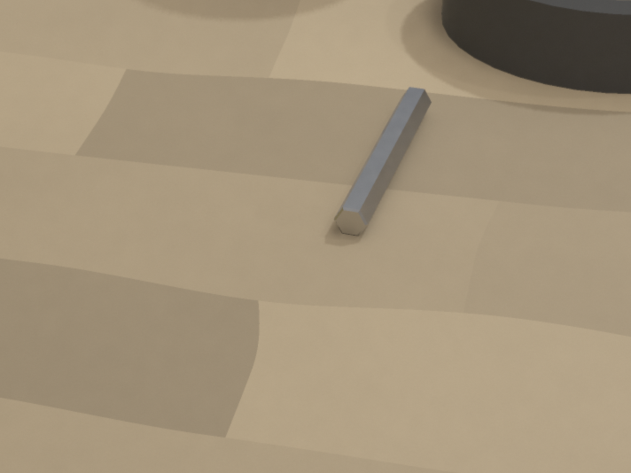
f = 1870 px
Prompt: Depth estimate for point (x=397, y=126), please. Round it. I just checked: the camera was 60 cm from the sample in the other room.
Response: 49 cm

